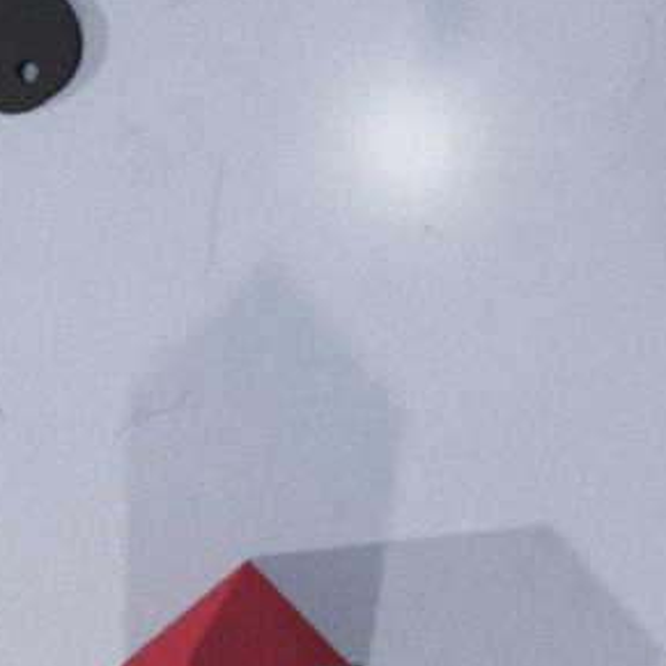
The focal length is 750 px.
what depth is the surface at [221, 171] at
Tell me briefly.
Roughly 5.8 inches.
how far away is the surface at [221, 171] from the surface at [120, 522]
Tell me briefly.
Looks like 3 inches.
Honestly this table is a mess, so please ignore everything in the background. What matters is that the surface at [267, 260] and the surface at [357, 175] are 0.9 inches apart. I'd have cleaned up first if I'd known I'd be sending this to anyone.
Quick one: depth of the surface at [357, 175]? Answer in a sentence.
The depth is 5.4 inches.
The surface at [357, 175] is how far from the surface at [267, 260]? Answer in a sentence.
I get 0.9 inches.
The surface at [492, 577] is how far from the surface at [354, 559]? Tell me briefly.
Straight line: 1.1 inches.
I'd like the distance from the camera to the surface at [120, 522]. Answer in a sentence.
It's 6.1 inches away.
